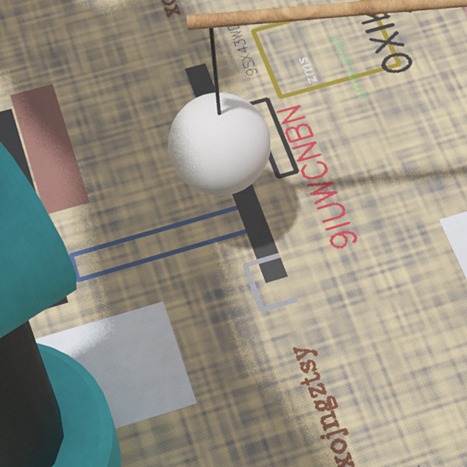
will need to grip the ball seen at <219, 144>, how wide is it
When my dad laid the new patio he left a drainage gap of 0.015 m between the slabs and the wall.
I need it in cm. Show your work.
Distance ~ 55.7 cm
Opposite edges: (183, 107), (255, 179)
Span in pixels = sqrt((255 - 183)**2 + (179 - 107)**2) = 102 px
Focal length ~ 1460 px
Real span = distance * span in pixels / focal length = 55.7 * 102 / 1460 = 3.9 cm
